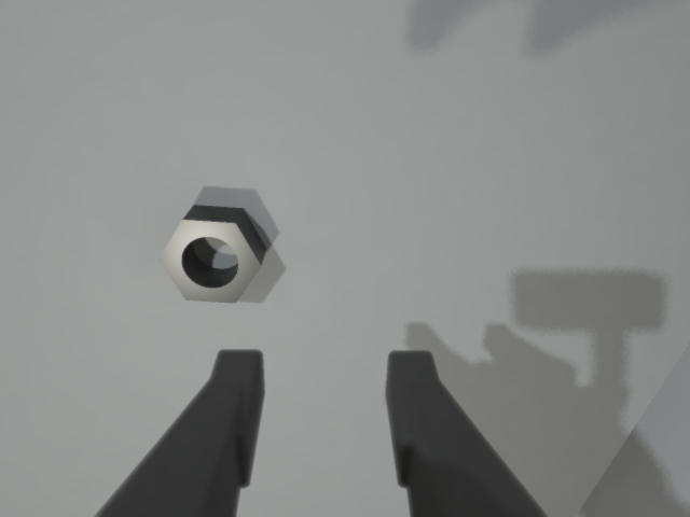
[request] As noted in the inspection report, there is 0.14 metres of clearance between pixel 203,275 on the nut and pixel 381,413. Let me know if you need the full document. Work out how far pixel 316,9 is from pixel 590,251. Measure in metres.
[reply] 0.187 metres
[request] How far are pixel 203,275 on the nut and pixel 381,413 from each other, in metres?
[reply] 0.14 metres
